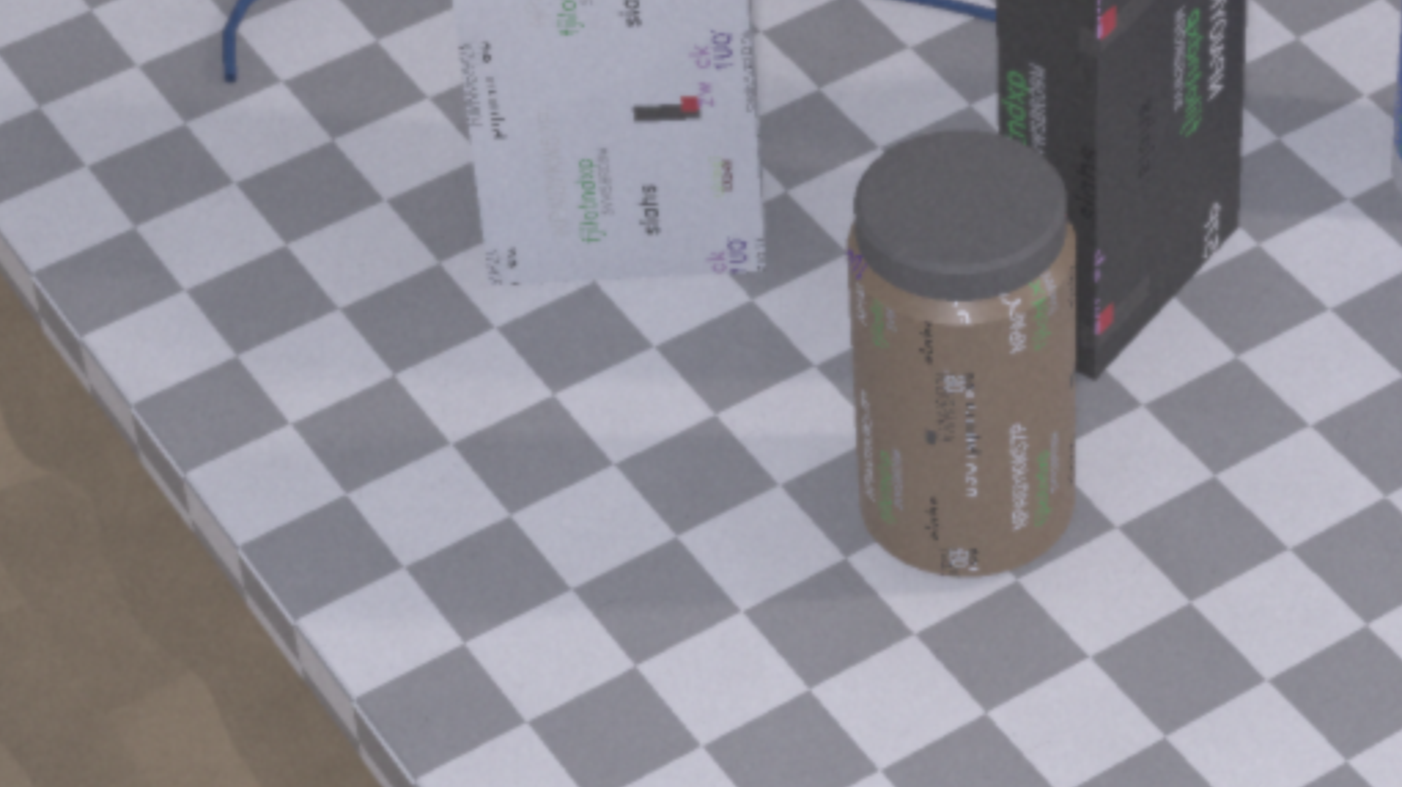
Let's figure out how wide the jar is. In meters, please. 0.07m
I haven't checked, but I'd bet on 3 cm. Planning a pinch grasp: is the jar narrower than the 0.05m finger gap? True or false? False
